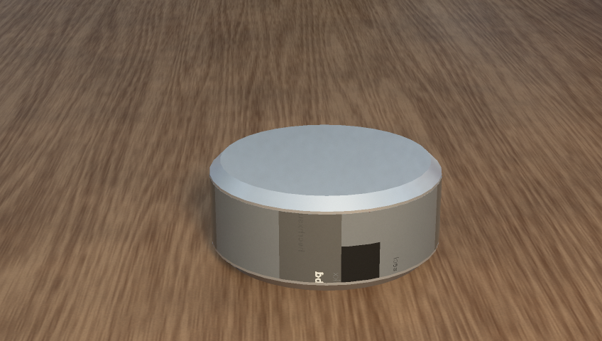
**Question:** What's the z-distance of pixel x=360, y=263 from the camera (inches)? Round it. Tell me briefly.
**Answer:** The depth at pixel x=360, y=263 is 14 in.

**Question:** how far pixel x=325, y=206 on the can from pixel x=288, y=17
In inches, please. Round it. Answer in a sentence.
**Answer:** The straight-line distance between pixel x=325, y=206 on the can and pixel x=288, y=17 is 18 in.

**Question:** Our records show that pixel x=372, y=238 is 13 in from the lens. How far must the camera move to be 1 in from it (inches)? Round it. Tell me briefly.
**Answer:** Going by the figure you gave, it's 12 in.

